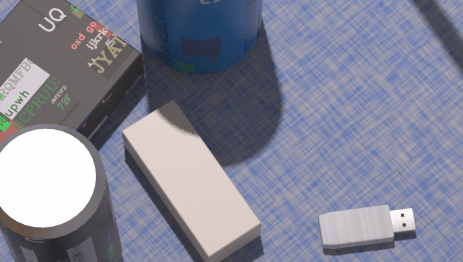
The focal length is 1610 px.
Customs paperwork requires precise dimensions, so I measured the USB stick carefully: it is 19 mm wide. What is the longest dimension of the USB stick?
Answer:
49 mm
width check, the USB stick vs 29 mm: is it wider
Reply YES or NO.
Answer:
NO
